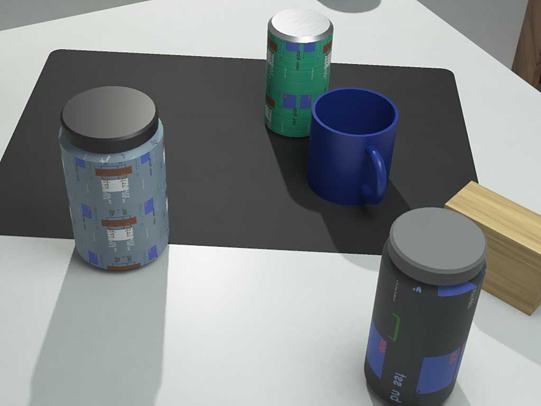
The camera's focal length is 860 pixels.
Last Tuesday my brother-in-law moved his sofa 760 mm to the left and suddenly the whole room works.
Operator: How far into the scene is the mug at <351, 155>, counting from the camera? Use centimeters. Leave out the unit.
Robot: 79.8
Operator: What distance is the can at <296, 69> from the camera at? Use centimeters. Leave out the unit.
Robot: 85.8
